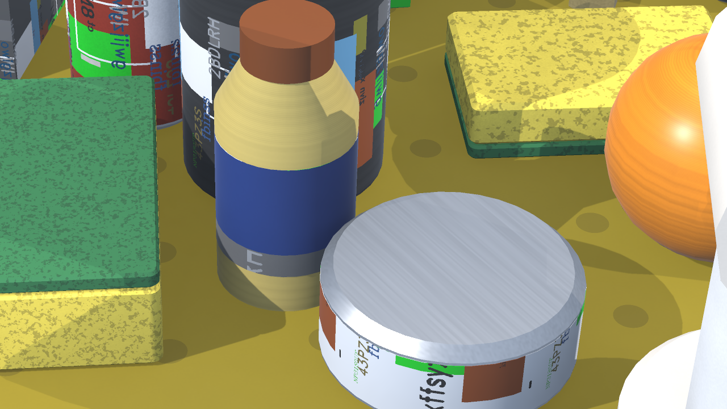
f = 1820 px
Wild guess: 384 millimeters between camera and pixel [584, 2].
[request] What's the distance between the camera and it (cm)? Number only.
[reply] 76.6
